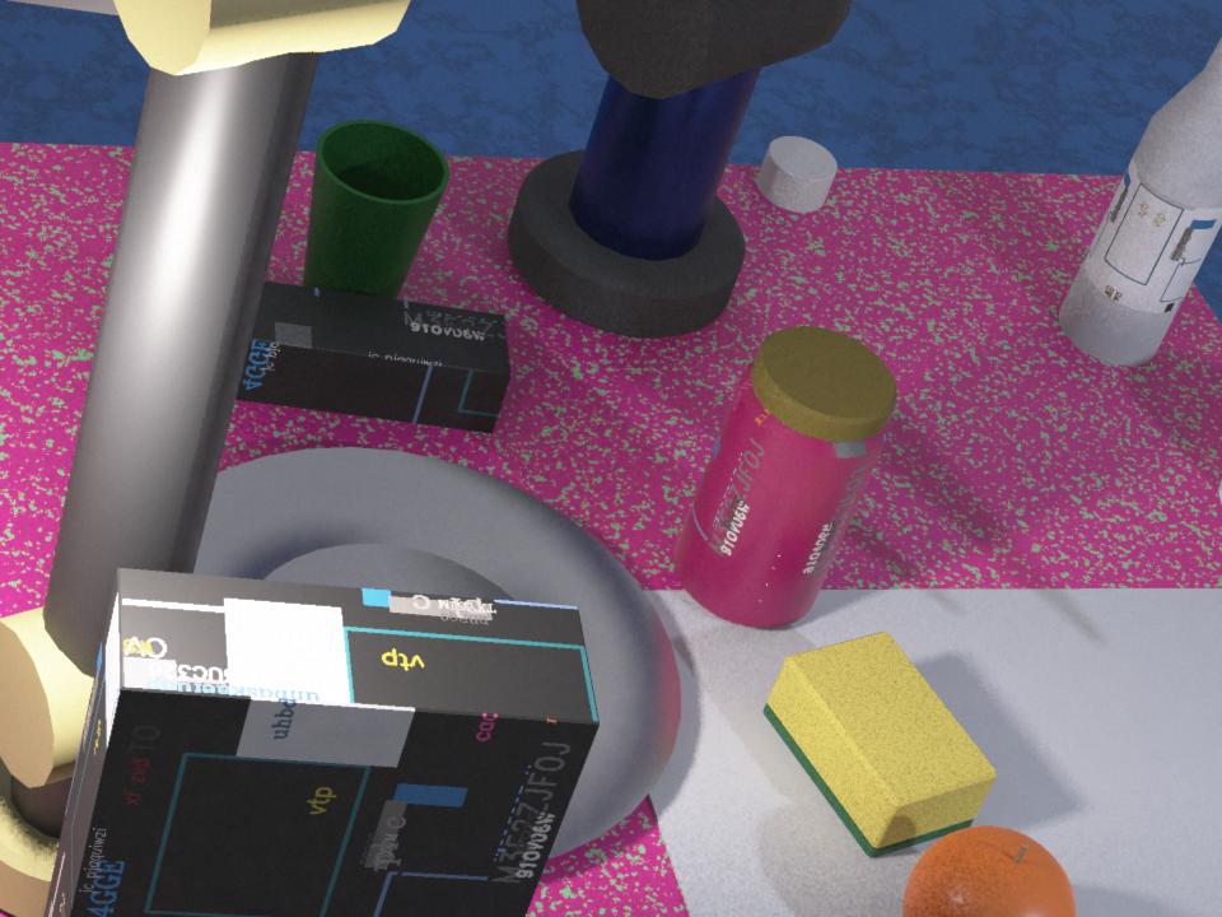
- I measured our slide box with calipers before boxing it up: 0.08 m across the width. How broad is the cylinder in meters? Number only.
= 0.04
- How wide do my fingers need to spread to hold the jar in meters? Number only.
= 0.07
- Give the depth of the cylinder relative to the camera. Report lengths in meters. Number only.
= 1.62
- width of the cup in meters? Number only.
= 0.06
